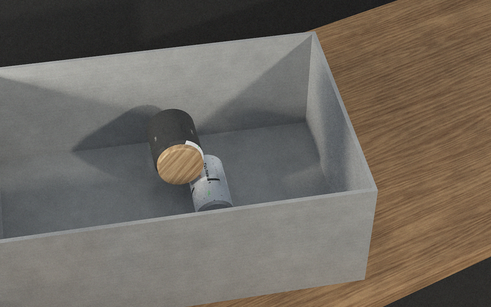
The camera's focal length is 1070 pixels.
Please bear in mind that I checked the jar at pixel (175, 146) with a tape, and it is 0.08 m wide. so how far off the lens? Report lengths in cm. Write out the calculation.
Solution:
True span ≈ 8.0 cm (from the question)
Opposite edges: (151, 152), (198, 140)
Span in the image = sqrt((198 - 151)^2 + (152 - 140)^2) = 49 px
Depth = focal length * true span / span in the image = 1070 * 8.0 / 49 = 174.7 cm
